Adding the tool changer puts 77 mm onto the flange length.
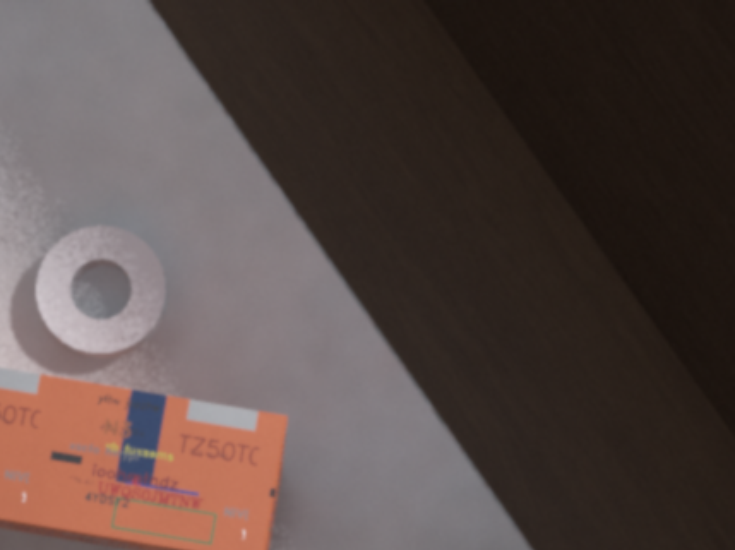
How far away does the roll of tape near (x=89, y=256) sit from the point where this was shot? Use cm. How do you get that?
Actual size ~ 6.8 cm
Edges: (36, 292), (167, 292)
Size in pixels = 167 - 36 = 131 px
Focal length ~ 1800 px
Depth = focal length * actual size / size in pixels = 1800 * 6.8 / 131 = 93.4 cm
